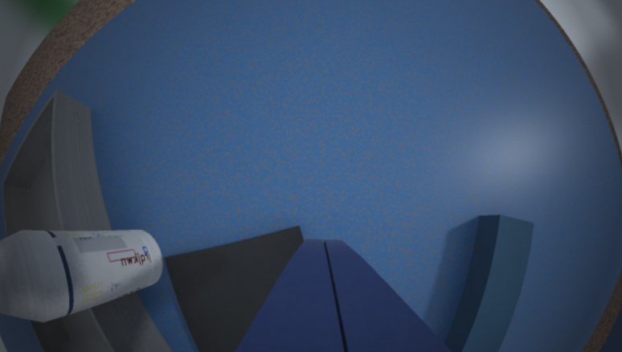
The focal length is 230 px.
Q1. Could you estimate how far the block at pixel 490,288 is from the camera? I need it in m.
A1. About 0.116 m from the camera.

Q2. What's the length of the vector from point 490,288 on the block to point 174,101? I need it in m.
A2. Roughly 0.291 m in a straight line.

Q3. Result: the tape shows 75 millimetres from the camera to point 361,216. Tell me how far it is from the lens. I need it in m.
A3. It's 0.075 m, as stated.

